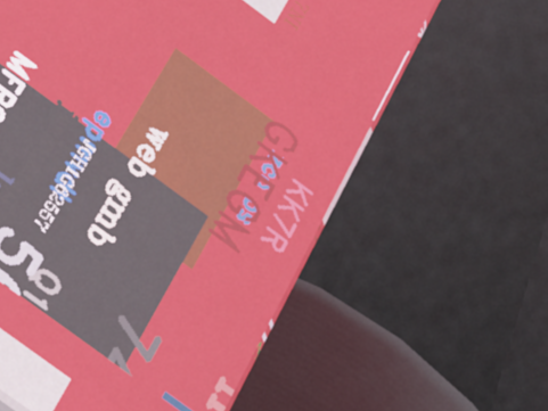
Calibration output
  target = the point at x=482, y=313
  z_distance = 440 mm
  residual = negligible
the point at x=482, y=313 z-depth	440 mm
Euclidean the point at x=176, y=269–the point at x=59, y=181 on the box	14 mm
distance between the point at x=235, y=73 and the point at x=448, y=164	147 mm
